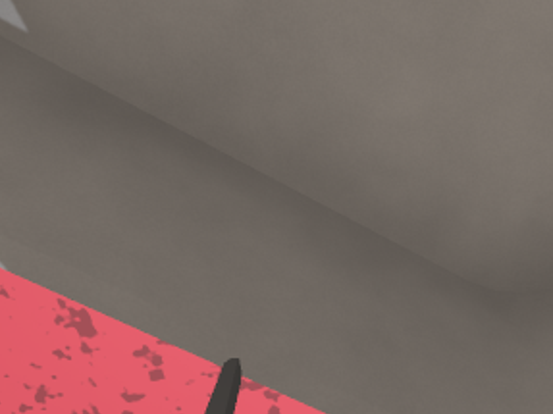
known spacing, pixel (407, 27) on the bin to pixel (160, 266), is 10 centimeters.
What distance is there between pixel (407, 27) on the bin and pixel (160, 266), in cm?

10

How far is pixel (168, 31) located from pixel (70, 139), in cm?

4

